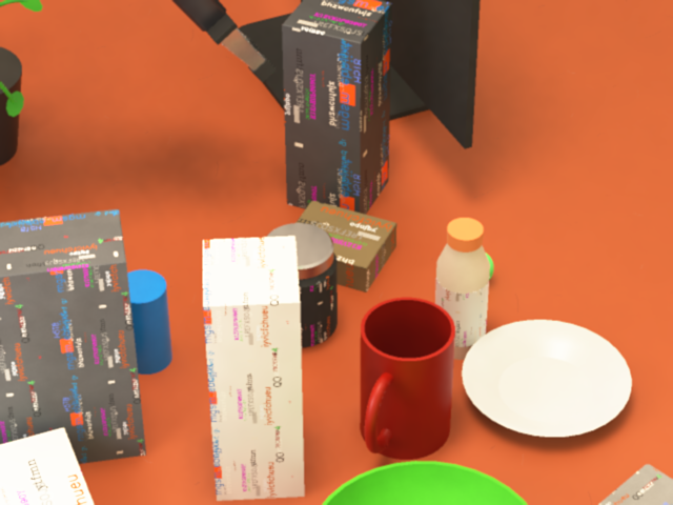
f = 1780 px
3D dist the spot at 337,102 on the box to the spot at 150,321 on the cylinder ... 0.27 m
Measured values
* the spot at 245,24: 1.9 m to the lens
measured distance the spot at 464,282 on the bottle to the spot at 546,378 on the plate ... 0.11 m
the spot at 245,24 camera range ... 1.9 m
